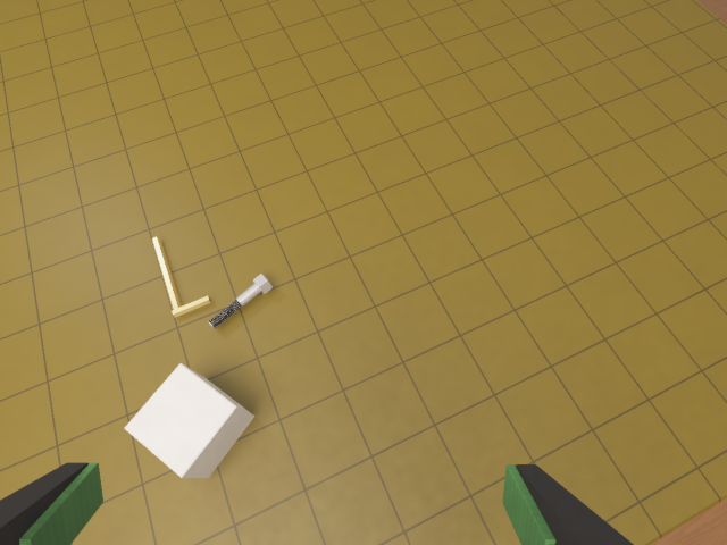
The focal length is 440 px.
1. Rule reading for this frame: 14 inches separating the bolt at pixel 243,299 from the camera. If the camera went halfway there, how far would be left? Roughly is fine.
7 inches.
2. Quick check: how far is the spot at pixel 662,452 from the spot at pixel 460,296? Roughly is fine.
7 inches.
